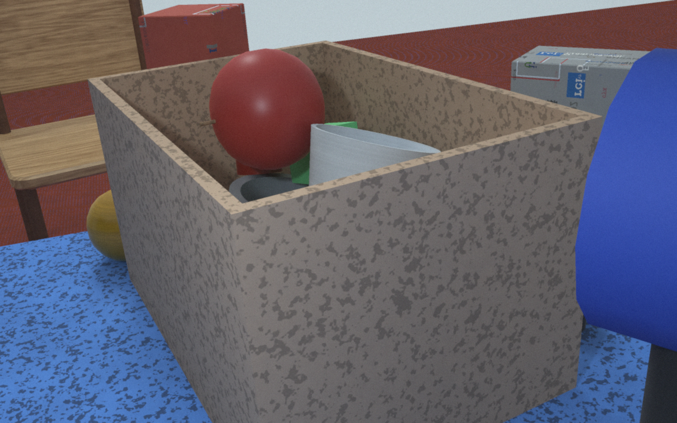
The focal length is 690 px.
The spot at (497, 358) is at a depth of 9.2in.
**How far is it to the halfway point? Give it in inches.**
4.6in

